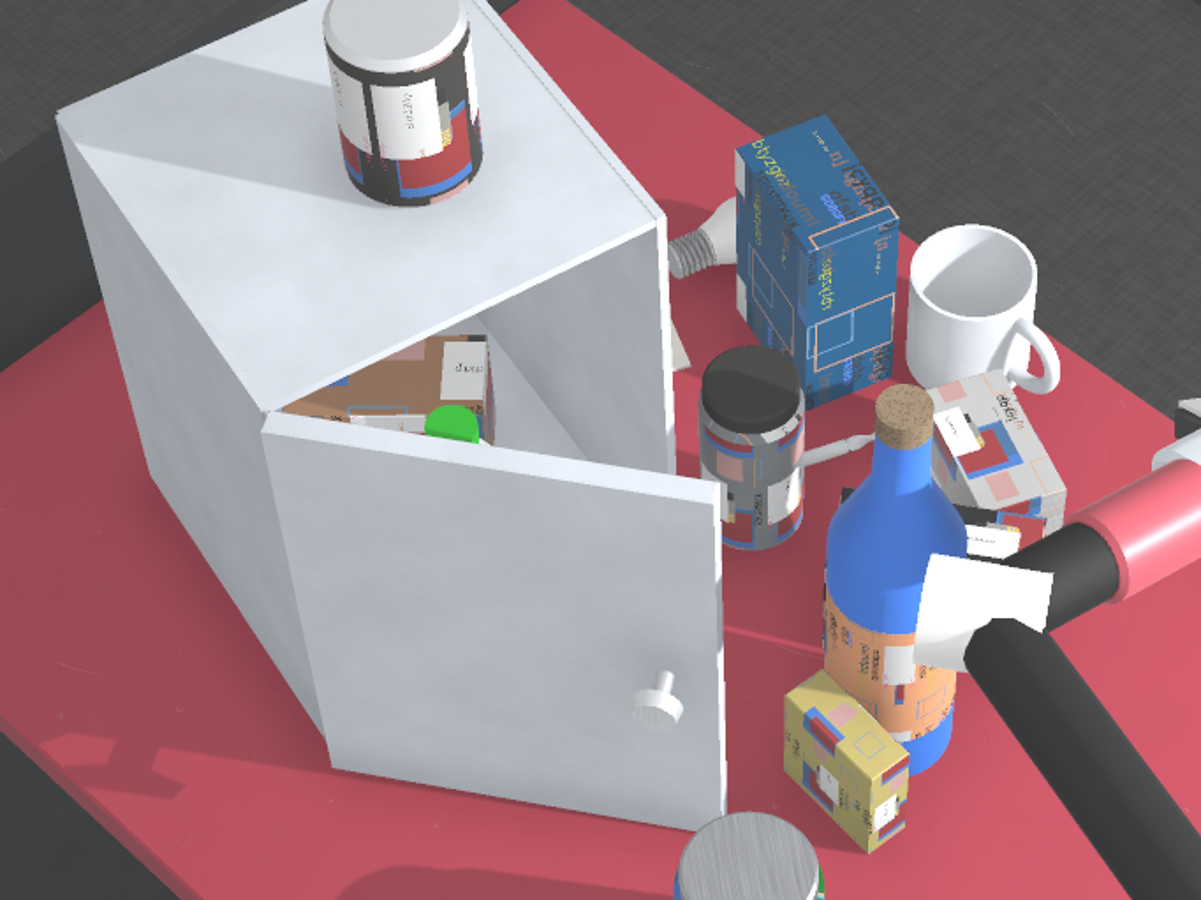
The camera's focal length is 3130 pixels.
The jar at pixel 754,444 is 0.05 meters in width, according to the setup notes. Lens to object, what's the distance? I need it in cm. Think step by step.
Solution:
Real span = 5.0 cm (given)
Edges: (699, 448), (803, 448)
Apparent span = 803 - 699 = 104 px
Distance = focal length * real span / apparent span = 3130 * 5.0 / 104 = 150.5 cm
